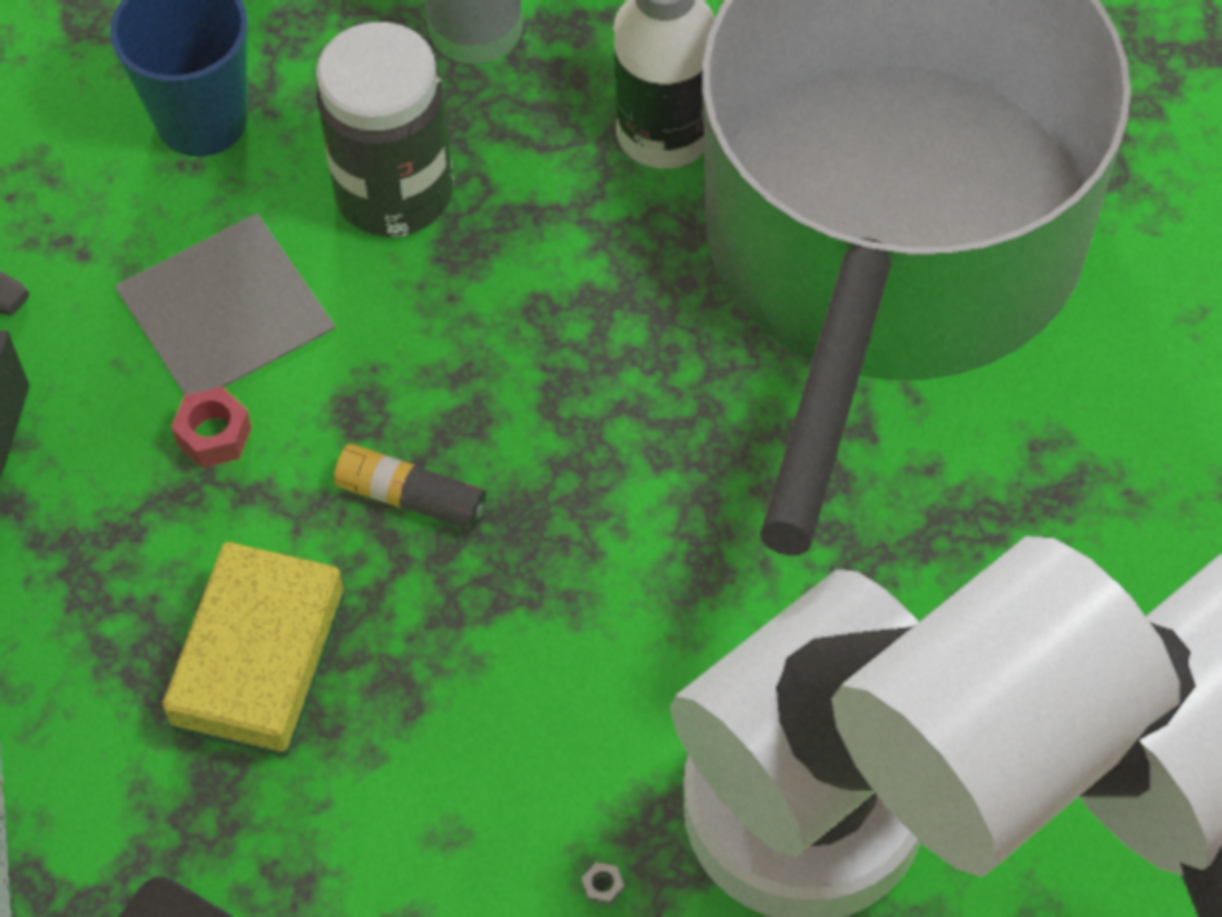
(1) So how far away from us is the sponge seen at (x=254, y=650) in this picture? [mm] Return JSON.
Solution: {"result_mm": 1188}
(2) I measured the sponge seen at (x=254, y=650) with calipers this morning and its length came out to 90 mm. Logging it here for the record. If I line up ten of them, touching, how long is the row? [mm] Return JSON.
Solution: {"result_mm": 900}
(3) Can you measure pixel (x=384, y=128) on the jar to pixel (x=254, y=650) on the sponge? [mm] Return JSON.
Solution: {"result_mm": 257}
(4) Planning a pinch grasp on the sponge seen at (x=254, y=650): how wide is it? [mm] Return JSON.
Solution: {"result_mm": 61}
